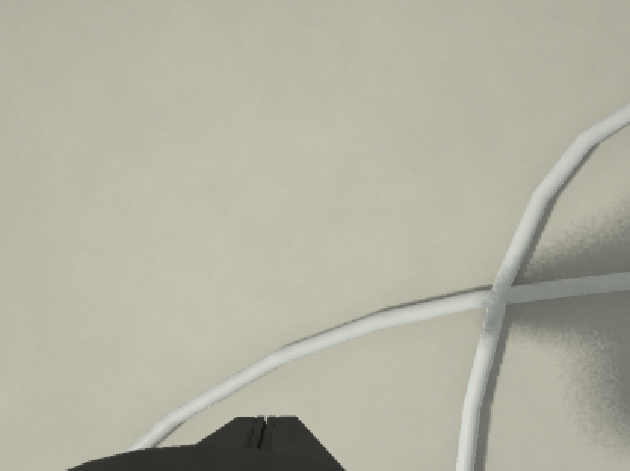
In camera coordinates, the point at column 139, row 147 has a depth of 233 mm.
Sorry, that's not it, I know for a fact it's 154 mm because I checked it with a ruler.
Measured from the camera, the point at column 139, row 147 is 154 mm away.
